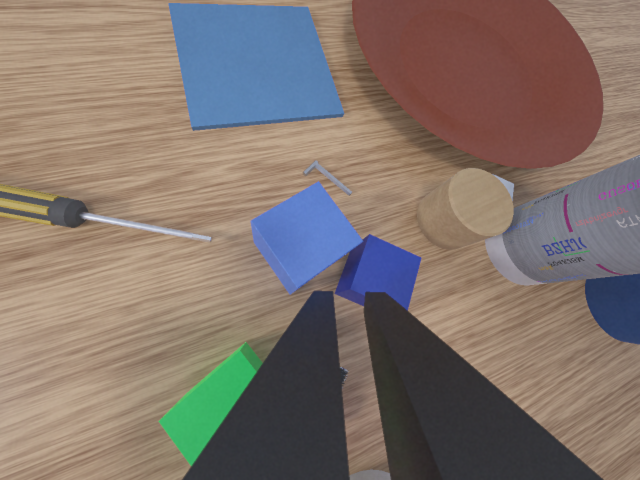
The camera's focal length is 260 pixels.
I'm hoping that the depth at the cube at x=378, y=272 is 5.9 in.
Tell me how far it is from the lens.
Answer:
5.3 in
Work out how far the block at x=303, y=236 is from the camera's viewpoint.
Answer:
4.8 in
